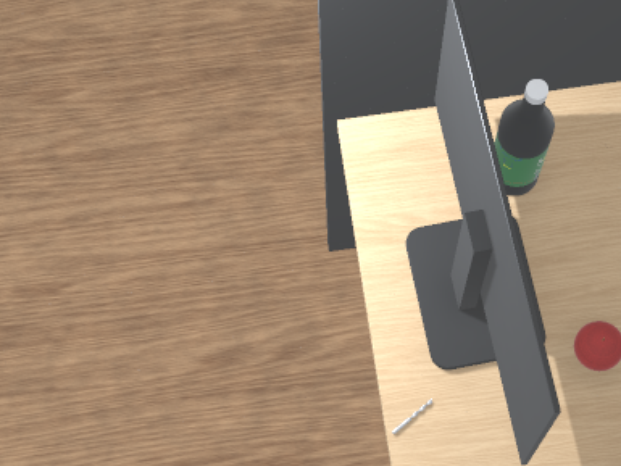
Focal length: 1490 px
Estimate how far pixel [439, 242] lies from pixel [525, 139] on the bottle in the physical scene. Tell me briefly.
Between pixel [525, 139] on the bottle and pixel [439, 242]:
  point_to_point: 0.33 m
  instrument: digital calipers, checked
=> The stated value is 0.33 m.
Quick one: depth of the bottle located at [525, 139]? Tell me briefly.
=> The camera is 2.86 m from the bottle located at [525, 139].
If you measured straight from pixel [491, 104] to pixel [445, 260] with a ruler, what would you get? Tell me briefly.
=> It comes to 0.37 m.
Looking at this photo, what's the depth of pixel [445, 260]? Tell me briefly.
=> 3.07 m from the camera.
